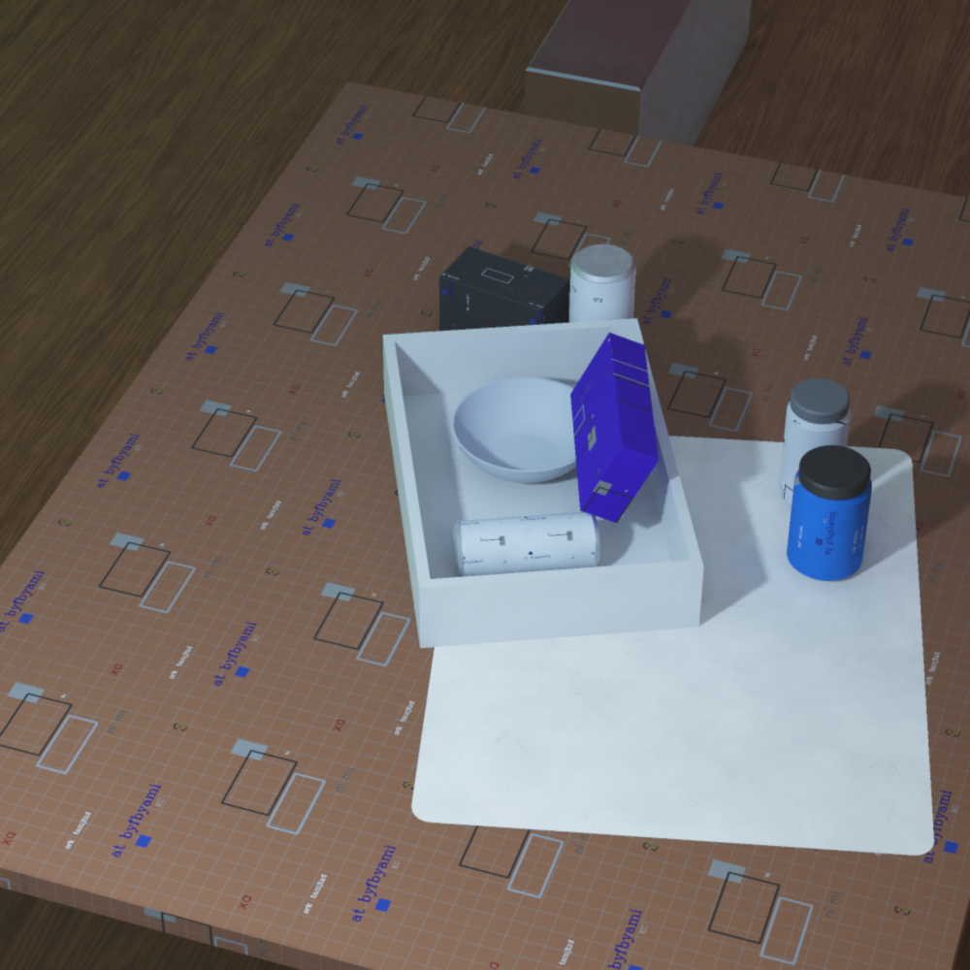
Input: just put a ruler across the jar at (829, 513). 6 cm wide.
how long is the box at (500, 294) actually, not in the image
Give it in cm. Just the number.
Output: 11
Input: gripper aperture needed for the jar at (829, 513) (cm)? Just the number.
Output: 6
